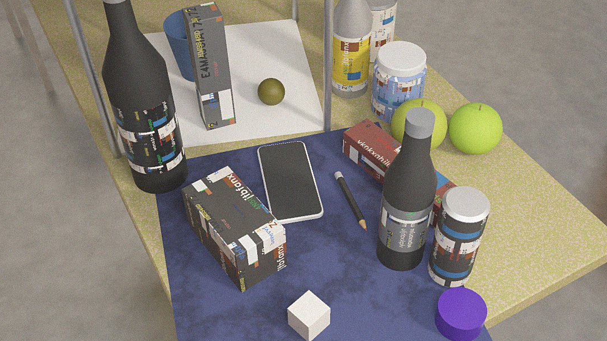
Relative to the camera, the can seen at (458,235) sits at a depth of 70 centimeters.
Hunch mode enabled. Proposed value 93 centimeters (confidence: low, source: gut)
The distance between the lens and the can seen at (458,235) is 70 centimeters.
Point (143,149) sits 83 centimeters from the camera.
